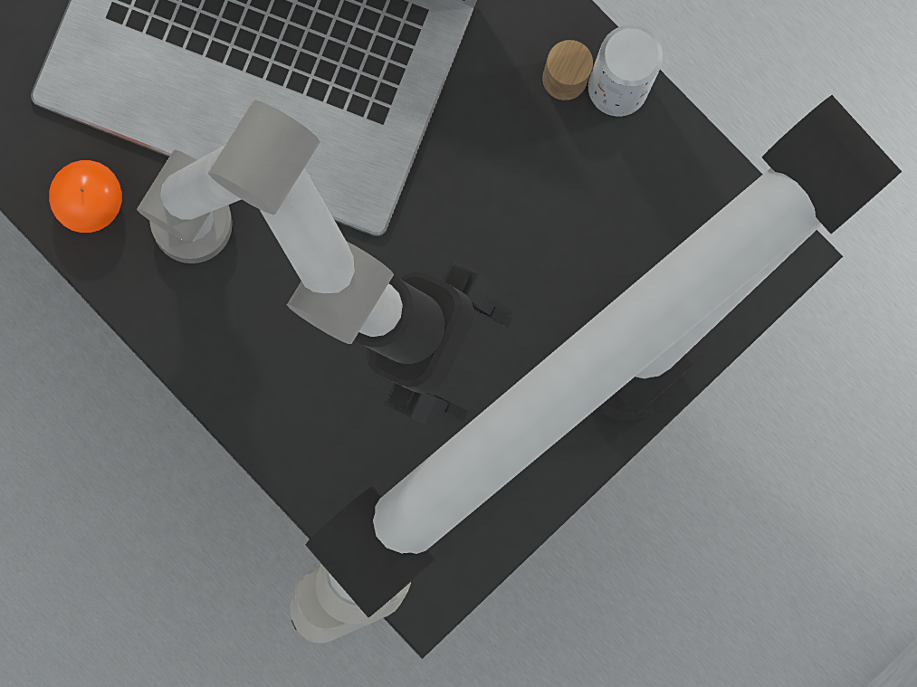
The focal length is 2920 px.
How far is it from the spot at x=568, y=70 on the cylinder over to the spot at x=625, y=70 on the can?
0.3ft
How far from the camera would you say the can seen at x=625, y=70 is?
8ft
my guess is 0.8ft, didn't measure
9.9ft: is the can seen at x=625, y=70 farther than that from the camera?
No
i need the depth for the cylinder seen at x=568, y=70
8.3ft
